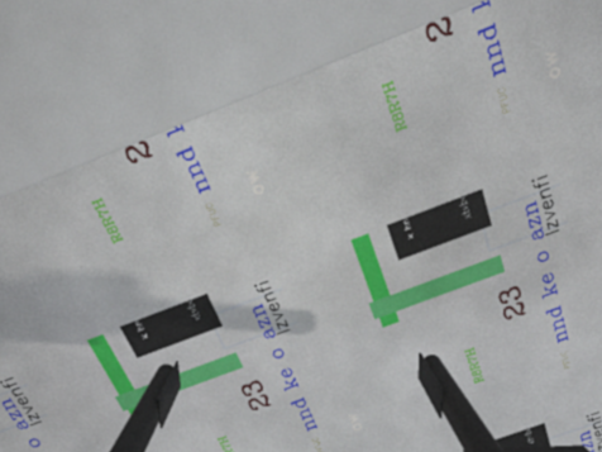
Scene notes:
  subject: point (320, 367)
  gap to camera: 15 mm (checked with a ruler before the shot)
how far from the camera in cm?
That 15 mm doesn't fit this picture. I'd estimate 14.7 centimeters.
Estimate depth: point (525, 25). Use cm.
12.1 centimeters
